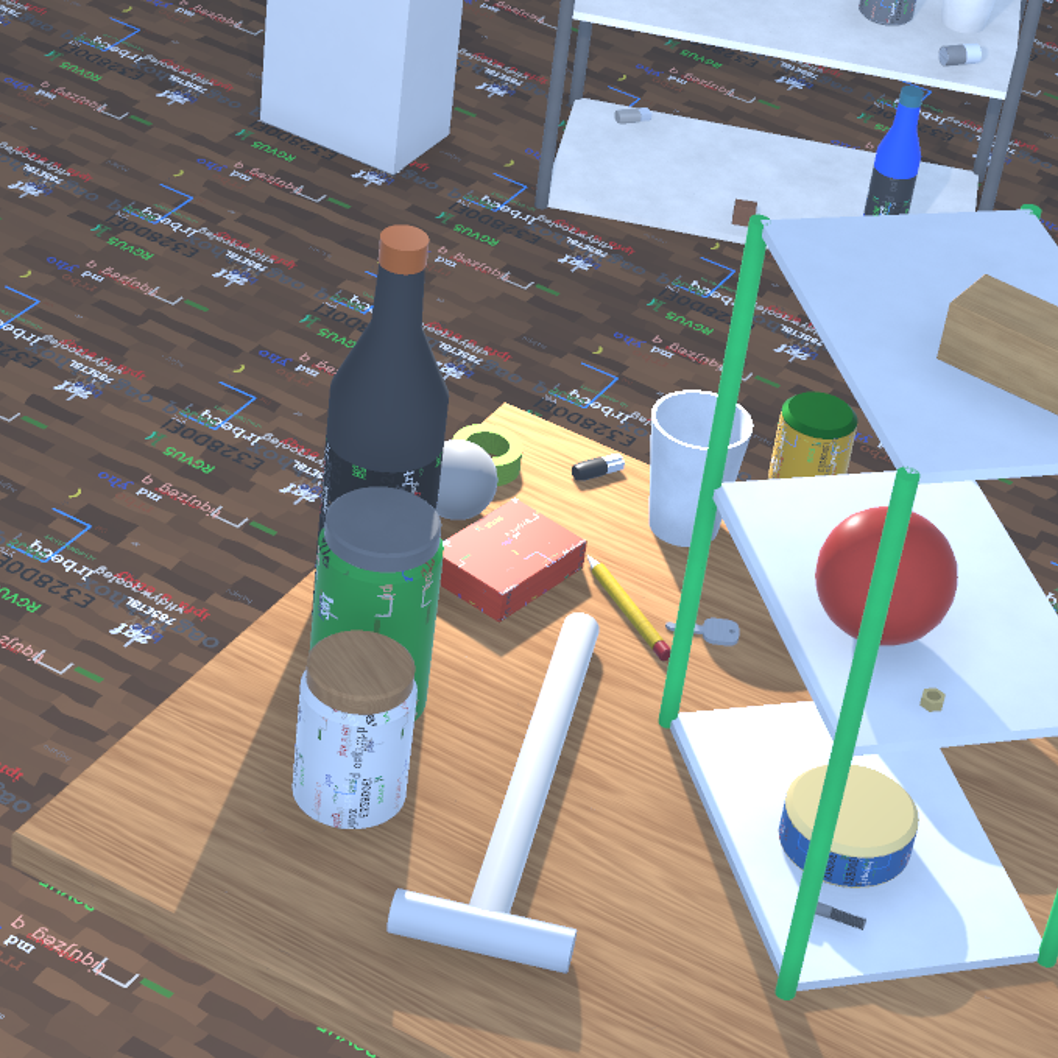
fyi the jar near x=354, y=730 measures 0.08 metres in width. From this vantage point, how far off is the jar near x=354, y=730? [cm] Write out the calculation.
Physical span = 8.0 cm, as given
Endpoints: (298, 725), (412, 734)
Span in the image = √((412 - 298)² + (734 - 725)²) = 114 px
Focal length ≈ 2900 px
Depth = focal length · physical span / span in the image = 2900 · 8.0 / 114 = 203.5 cm
